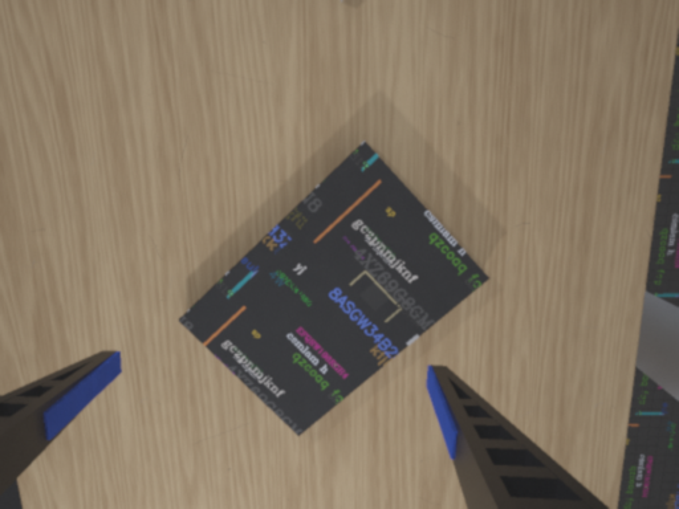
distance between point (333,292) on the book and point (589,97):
9.3 inches
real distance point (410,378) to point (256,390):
5.1 inches
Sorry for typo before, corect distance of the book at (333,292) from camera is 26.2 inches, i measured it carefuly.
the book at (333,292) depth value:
26.2 inches
